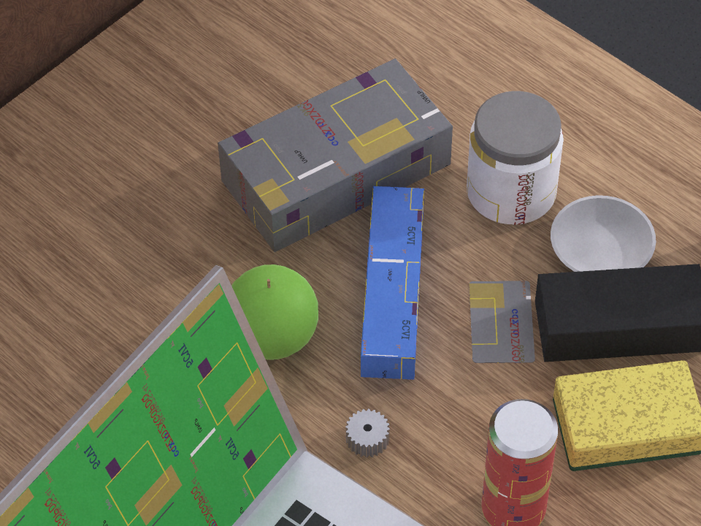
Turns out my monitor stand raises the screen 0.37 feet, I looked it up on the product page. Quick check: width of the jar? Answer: around 0.3 feet
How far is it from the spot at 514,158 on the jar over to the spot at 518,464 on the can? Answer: around 1 foot
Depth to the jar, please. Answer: around 5.5 feet
